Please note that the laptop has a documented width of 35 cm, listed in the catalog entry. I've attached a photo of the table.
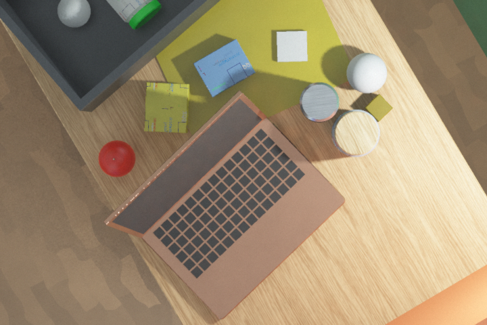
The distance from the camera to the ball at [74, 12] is 260 cm.
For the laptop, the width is 35 cm.
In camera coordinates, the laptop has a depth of 266 cm.
